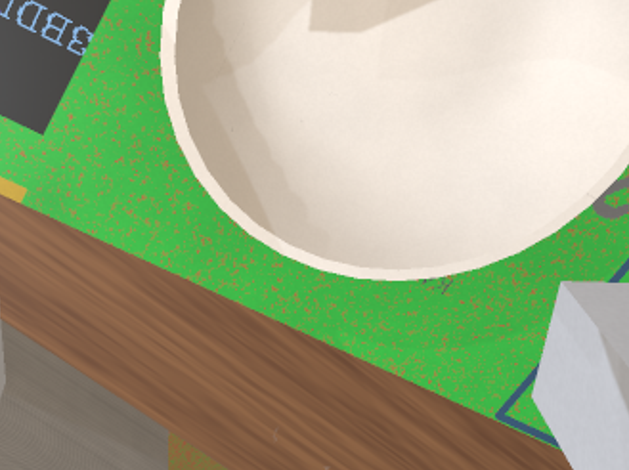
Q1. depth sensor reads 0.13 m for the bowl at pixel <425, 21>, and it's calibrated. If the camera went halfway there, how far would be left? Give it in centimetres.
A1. 6.5 cm

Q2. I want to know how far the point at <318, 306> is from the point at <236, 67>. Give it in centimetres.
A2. About 5.5 cm

